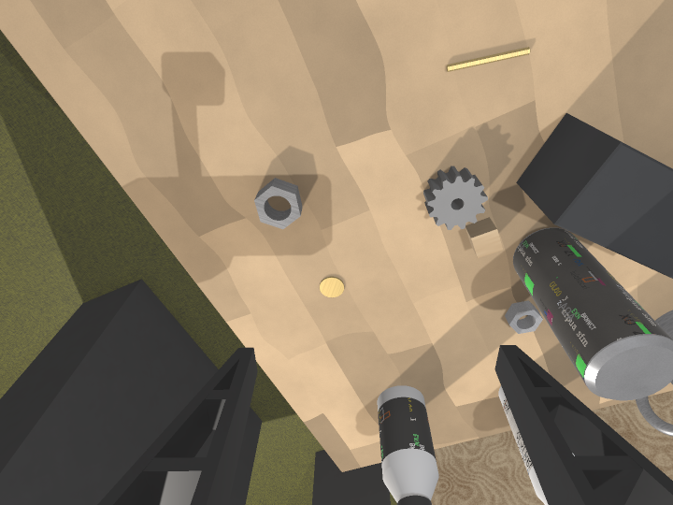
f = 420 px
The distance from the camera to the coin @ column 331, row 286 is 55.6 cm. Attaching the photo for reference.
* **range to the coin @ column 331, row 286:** 55.6 cm
